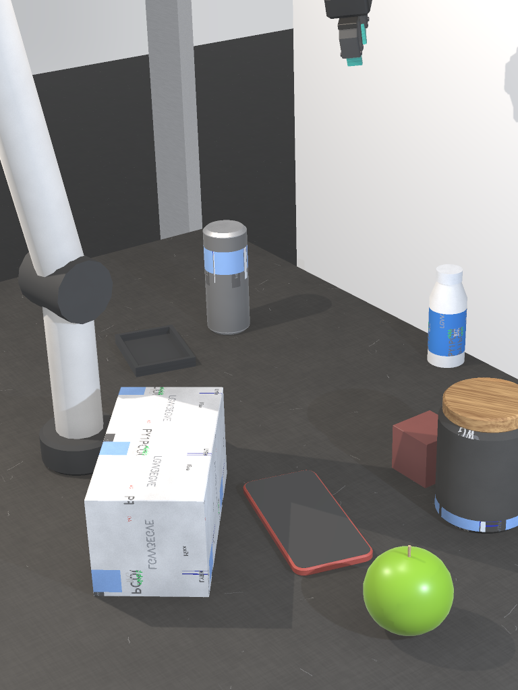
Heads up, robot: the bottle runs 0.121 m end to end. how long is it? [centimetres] 12.1
